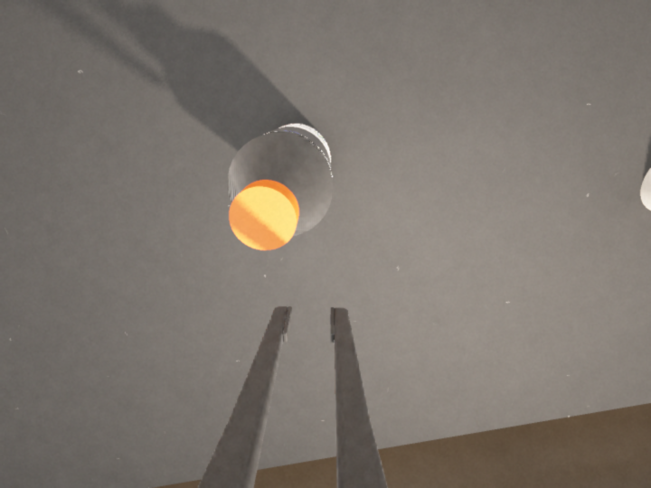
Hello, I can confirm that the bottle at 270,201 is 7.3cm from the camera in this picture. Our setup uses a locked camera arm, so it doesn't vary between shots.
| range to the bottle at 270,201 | 7.3cm |
